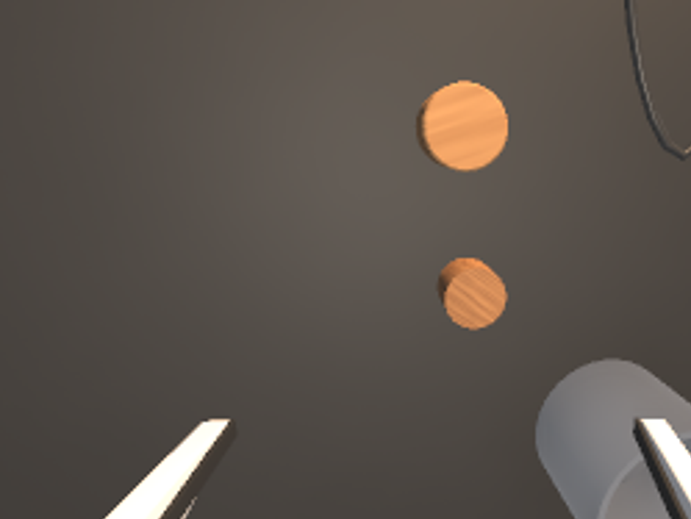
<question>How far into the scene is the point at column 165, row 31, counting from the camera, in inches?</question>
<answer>The depth is 10.2 in.</answer>
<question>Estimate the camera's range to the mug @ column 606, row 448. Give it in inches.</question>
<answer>It's about 8.7 in away.</answer>
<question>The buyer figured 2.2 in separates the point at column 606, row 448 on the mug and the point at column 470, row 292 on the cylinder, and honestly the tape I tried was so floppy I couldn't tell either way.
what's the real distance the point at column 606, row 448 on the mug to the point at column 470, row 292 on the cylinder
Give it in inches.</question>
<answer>About 3.5 in.</answer>
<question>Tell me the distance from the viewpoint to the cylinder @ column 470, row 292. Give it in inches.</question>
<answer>Depth: 9.9 in.</answer>
